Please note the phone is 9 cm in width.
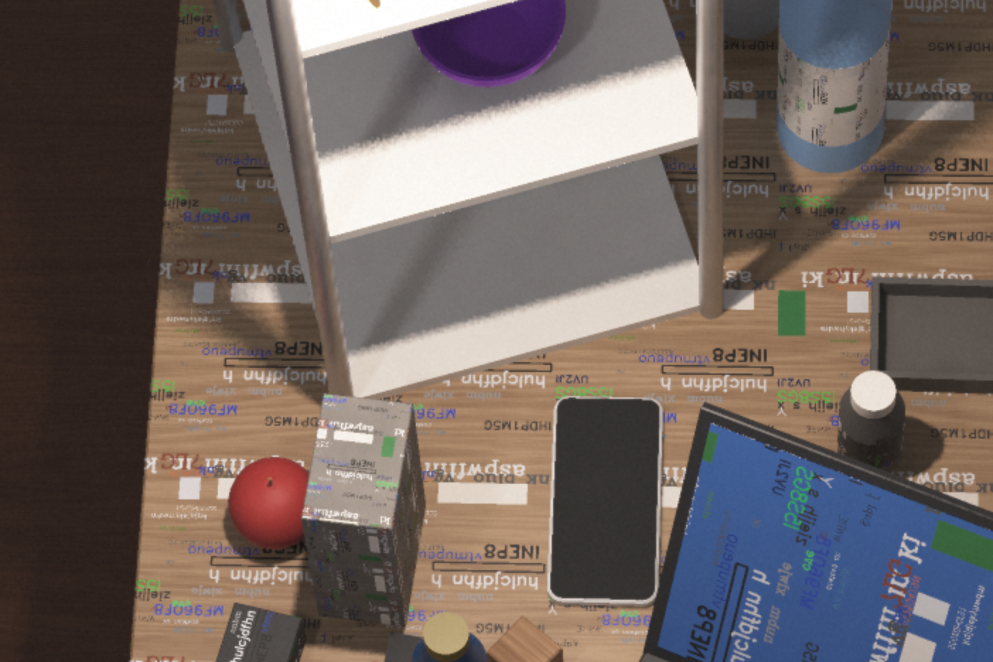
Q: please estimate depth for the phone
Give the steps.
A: Real size = 9.0 cm (from the question)
Opposite edges: (551, 499), (660, 502)
Size in the image = √((660 - 551)² + (502 - 499)²) = 109 px
Focal length ≈ 4850 px
Distance = focal length × real size / size in the image = 4850 × 9.0 / 109 = 400.5 cm
